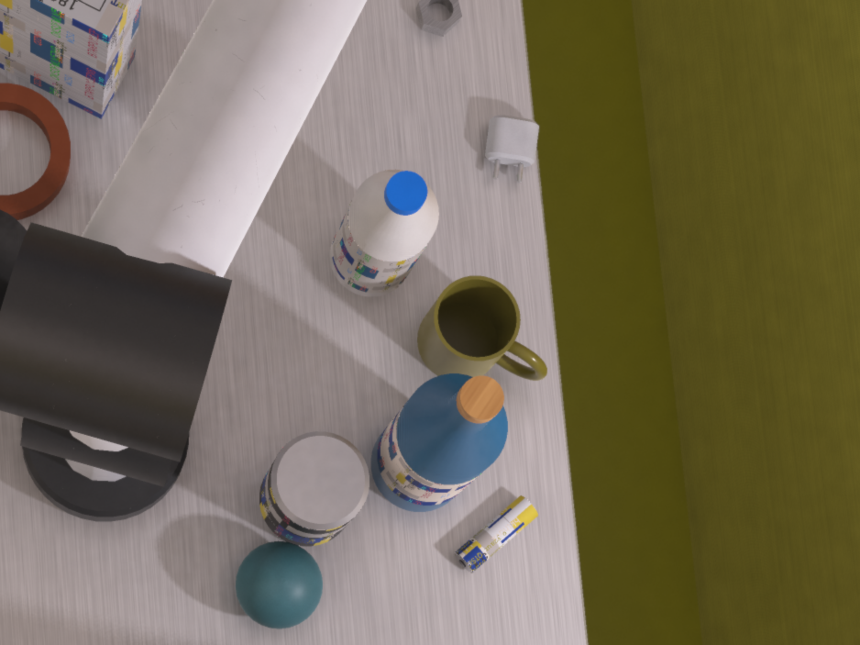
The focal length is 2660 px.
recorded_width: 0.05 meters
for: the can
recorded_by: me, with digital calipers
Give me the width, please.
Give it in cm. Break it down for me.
Physical size ≈ 5.0 cm (as stated)
No estimate is needed, so the answer is 5.0 cm.
